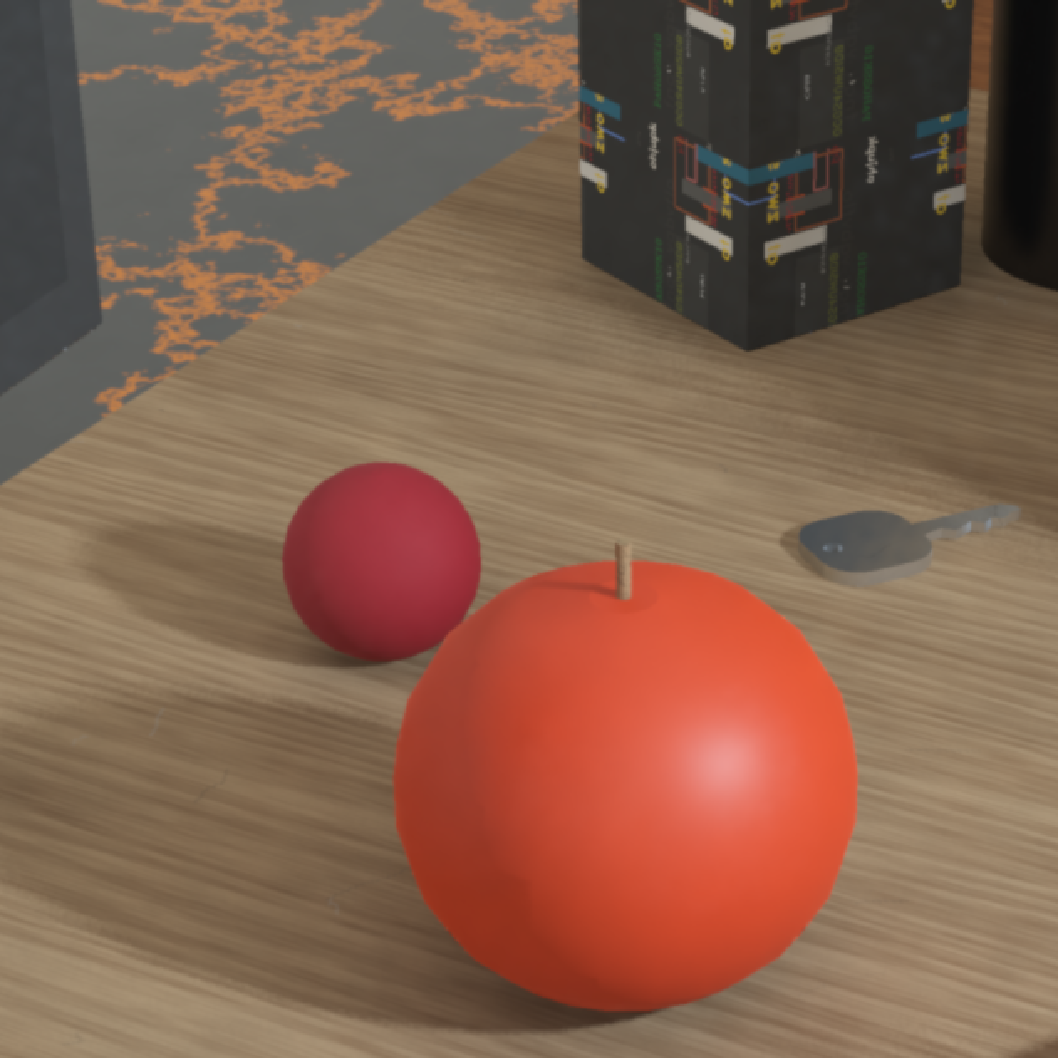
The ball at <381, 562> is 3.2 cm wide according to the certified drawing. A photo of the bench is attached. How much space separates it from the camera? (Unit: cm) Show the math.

Physical size = 3.2 cm (given)
Edges: (282, 562), (480, 562)
Apparent size = 480 - 282 = 198 px
Focal length: about 3340 px
Depth = focal length * physical size / apparent size = 3340 * 3.2 / 198 = 54.0 cm
